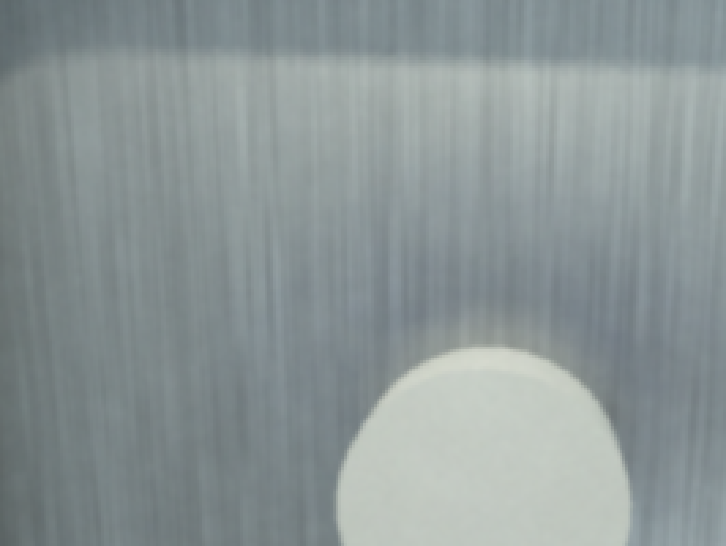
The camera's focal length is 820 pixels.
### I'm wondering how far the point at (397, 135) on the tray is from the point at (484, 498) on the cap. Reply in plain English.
About 75 mm, straight-line.

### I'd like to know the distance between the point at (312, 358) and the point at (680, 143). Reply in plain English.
~89 mm

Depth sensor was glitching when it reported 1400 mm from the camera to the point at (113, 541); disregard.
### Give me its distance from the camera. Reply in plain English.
It's roughly 195 mm from the lens.

